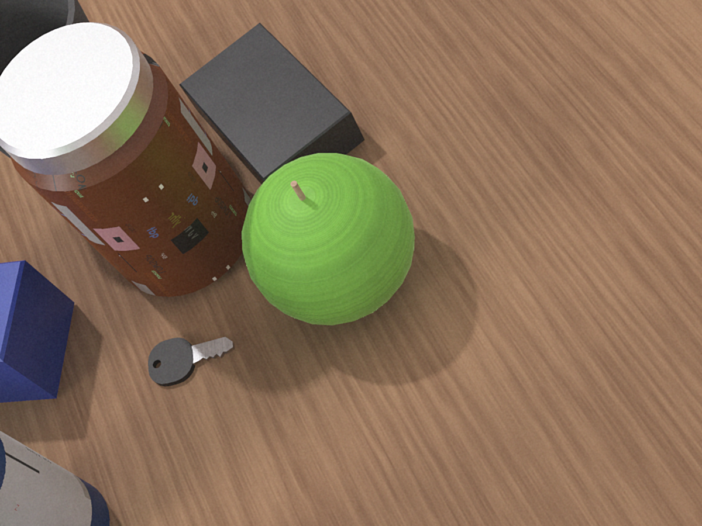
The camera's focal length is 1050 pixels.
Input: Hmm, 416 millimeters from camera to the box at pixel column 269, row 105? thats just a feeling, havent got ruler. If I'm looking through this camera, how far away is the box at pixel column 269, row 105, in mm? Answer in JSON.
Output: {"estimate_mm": 478}
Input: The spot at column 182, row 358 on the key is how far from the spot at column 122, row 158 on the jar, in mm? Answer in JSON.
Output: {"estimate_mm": 103}
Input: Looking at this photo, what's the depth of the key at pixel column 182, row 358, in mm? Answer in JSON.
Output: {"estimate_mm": 451}
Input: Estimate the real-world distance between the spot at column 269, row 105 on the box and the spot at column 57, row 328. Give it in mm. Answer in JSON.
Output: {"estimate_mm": 139}
